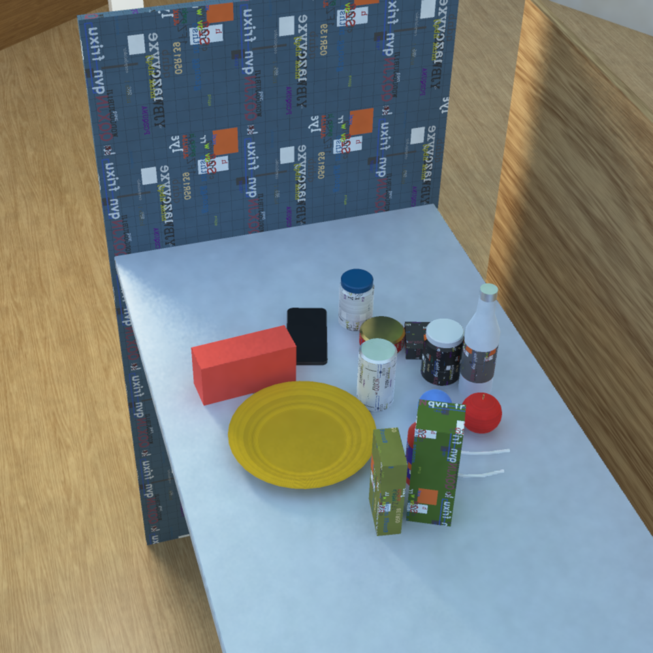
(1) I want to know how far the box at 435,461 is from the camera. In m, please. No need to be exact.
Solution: 1.7 metres.
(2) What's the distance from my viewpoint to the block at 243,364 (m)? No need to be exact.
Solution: 2 metres.
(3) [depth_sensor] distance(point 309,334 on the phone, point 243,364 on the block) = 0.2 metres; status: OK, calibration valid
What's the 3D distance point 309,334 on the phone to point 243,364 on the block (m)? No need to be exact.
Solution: 0.2 metres.
